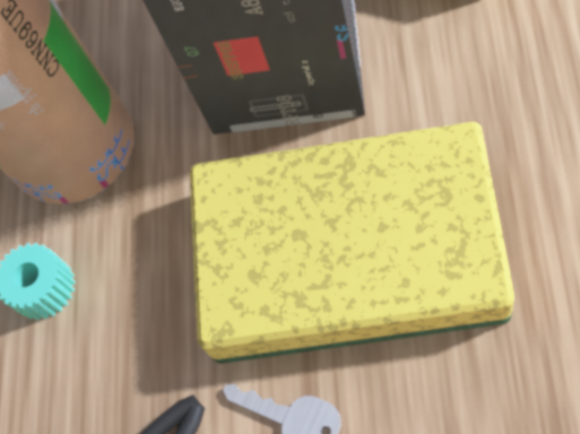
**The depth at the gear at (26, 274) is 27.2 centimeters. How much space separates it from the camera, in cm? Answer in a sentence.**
The range from the camera to the gear at (26, 274) is 27.2 centimeters.

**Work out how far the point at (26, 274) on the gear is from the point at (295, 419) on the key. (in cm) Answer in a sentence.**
The direct distance between the point at (26, 274) on the gear and the point at (295, 419) on the key works out to 8.5 centimeters.

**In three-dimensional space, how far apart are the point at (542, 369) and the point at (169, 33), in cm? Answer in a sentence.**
The Euclidean distance from the point at (542, 369) to the point at (169, 33) measures 12.5 centimeters.

